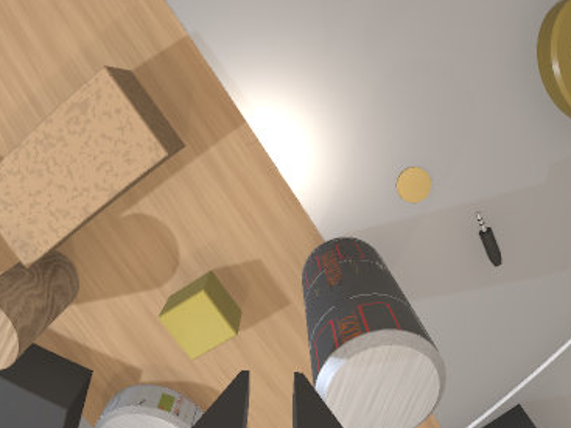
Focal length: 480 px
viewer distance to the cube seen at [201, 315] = 11 inches
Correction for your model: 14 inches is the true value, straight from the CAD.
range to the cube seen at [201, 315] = 14 inches
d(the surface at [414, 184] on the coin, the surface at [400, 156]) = 1 inch
